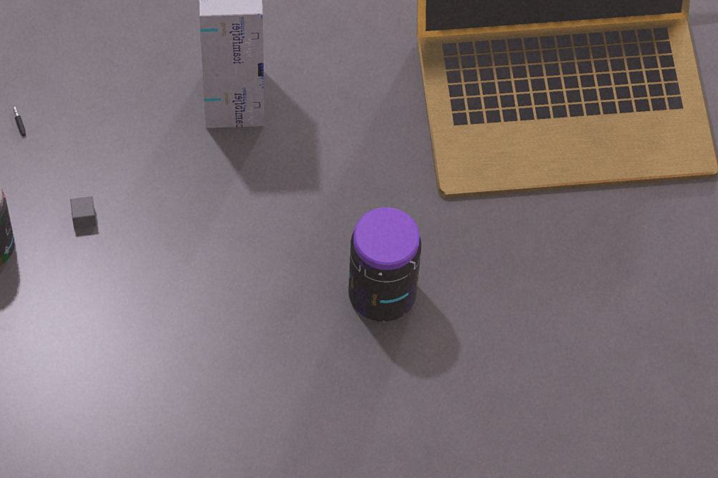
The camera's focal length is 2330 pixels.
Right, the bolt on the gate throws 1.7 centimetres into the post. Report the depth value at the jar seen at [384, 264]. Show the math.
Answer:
Real size ~ 7.3 cm
Opposite edges: (349, 262), (419, 266)
Size in the image = sqrt((419 - 349)**2 + (266 - 262)**2) = 70 px
Distance = focal length * real size / size in the image = 2330 * 7.3 / 70 = 243.0 cm
